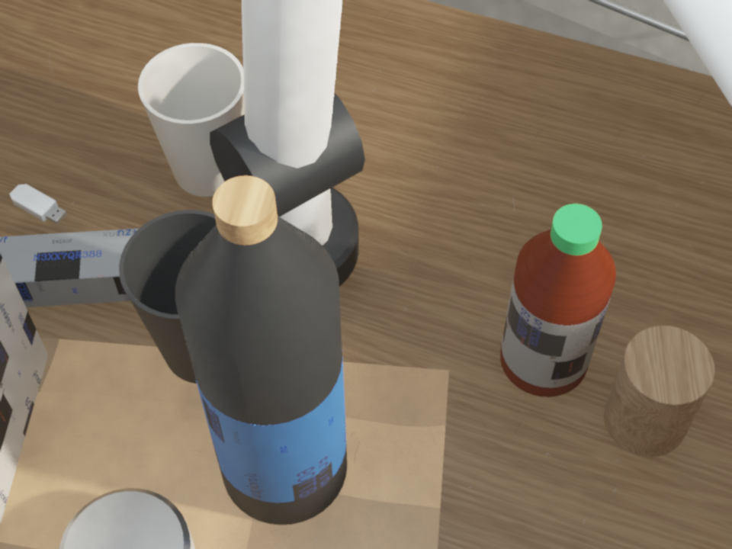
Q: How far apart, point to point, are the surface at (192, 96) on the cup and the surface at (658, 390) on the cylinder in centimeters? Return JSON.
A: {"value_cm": 43.1}
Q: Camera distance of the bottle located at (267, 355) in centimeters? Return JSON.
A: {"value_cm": 61.2}
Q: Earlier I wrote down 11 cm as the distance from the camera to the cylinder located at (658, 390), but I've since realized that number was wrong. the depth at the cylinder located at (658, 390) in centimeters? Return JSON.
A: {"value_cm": 77.1}
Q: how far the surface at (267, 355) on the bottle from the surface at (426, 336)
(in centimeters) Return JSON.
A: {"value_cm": 29.3}
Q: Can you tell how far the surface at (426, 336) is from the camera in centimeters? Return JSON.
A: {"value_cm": 88.9}
